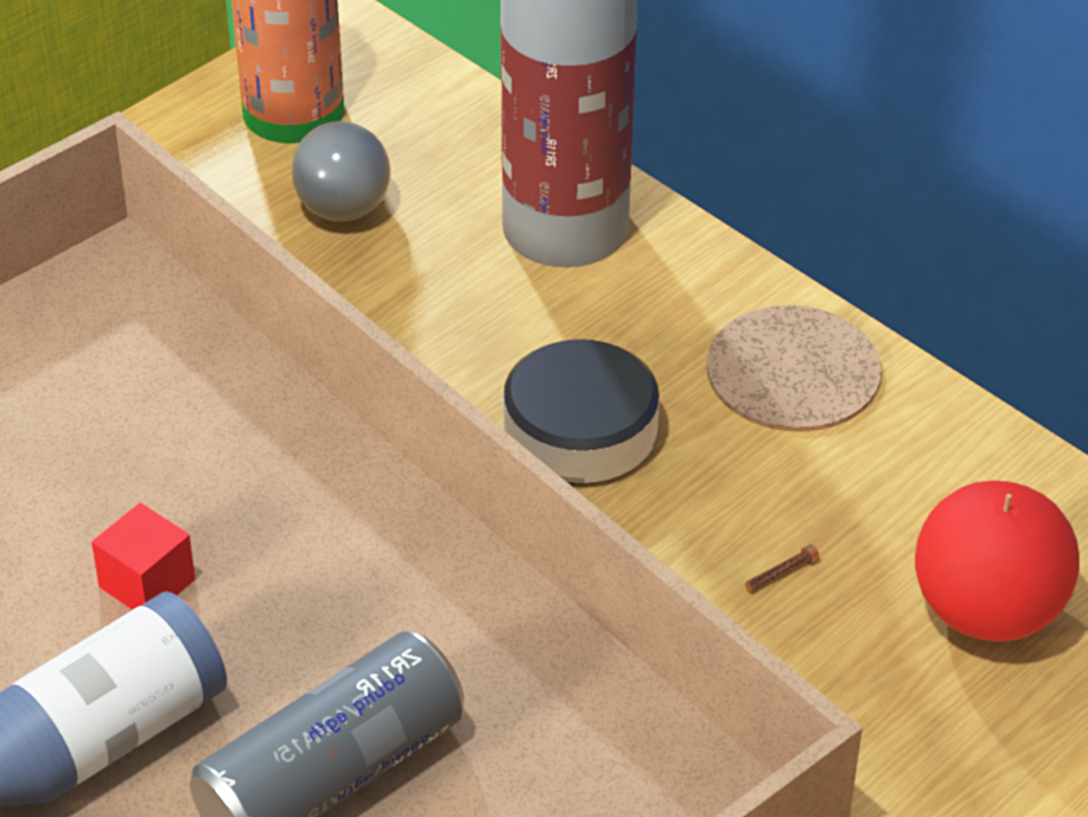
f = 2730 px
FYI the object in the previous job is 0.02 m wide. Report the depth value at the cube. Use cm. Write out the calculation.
True size ≈ 5.3 cm
Endpoints: (105, 591), (181, 530)
Size in pixels = √((181 − 105)² + (591 − 530)²) = 97 px
Depth = focal length × true size ÷ size in pixels = 2730 × 5.3 ÷ 97 = 149.2 cm
